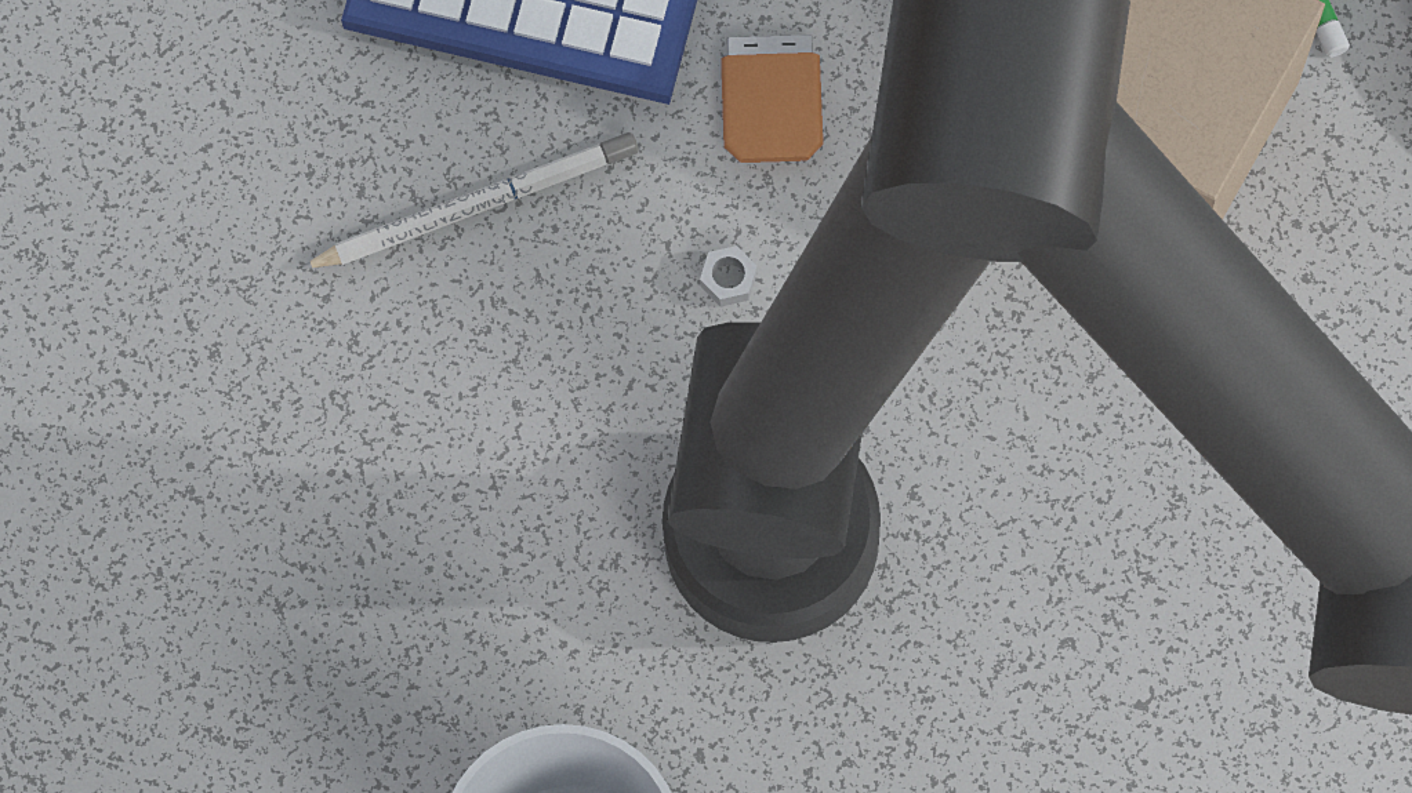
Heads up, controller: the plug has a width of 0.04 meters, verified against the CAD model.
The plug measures 0.04 meters across.
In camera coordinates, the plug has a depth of 1.77 meters.
